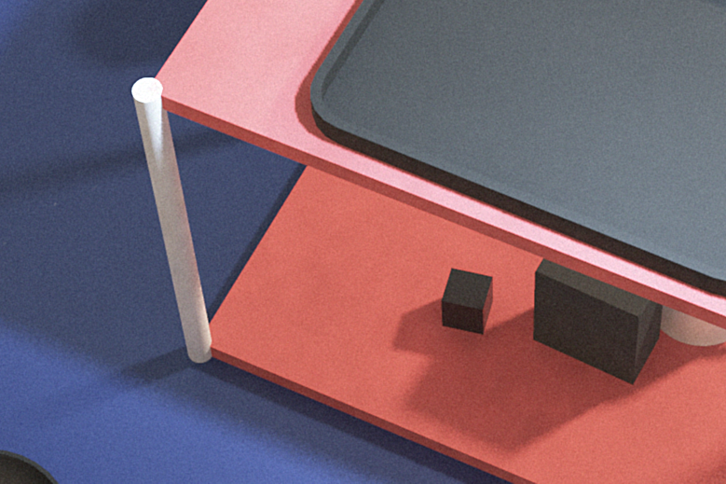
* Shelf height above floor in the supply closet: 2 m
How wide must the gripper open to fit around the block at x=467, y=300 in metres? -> 0.03 m
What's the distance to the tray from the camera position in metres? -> 1.39 m
